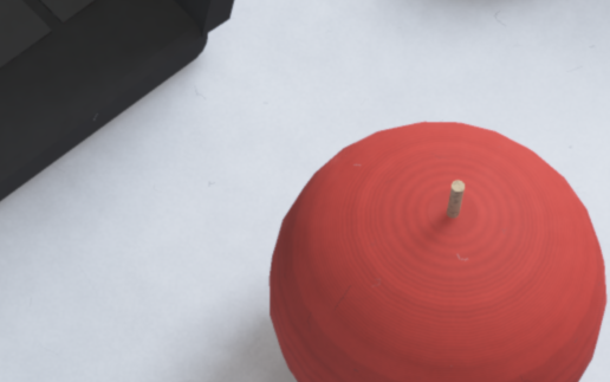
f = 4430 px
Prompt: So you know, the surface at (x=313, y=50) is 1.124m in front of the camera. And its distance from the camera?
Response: No need to estimate: it's 1.124m.

